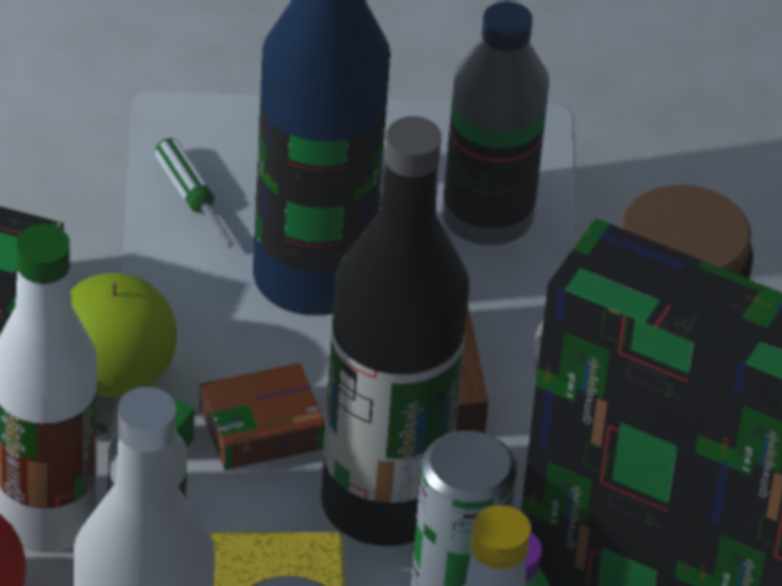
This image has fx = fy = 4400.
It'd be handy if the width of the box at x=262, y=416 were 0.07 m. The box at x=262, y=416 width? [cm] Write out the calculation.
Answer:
Depth ≈ 263.9 cm
Edge pixels: (208, 427), (317, 404)
Size in pixels = √((317 - 208)² + (427 - 404)²) = 111 px
Physical size = depth · size in pixels / focal length = 263.9 · 111 / 4400 = 6.7 cm
